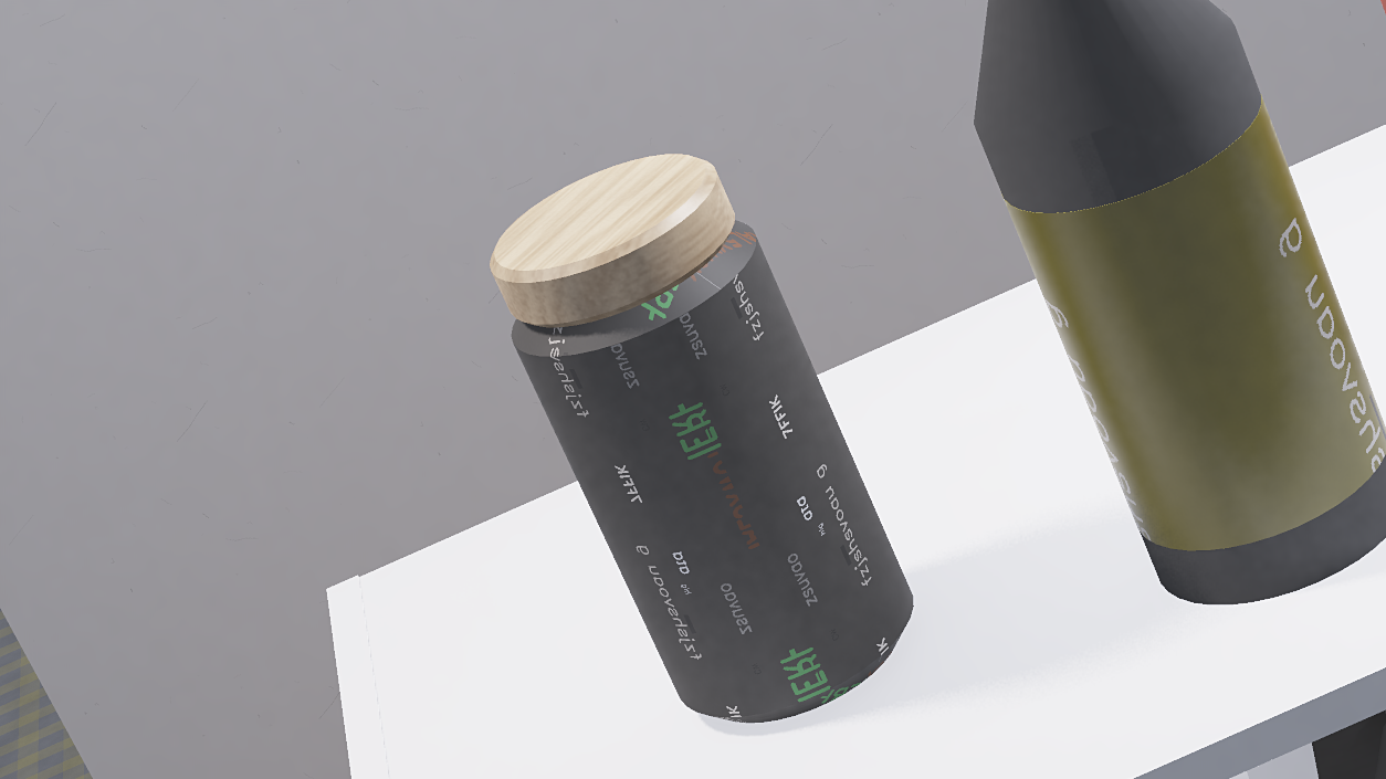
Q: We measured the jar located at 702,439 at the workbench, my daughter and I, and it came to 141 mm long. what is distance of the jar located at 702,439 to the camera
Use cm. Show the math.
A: Actual span = 14.1 cm (from the question)
Edges: (585, 178), (817, 706)
Apparent span = sqrt((817 - 585)**2 + (706 - 178)**2) = 577 px
Focal length ~ 4110 px
Depth = focal length * actual span / apparent span = 4110 * 14.1 / 577 = 100.4 cm
